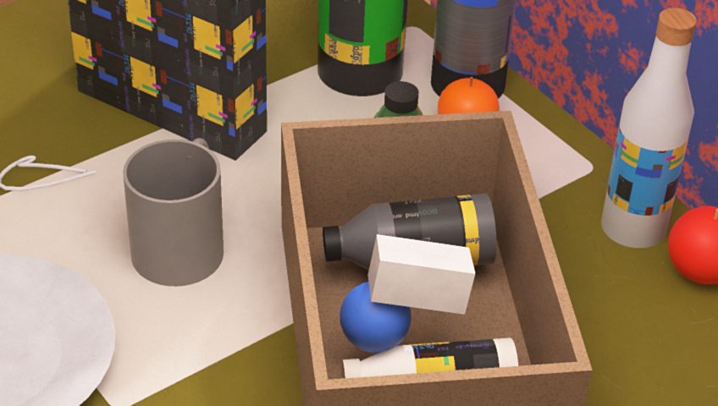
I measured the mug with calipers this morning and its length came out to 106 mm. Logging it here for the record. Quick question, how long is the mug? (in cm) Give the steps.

True span ~ 10.6 cm (as stated)
Answer: 10.6 cm
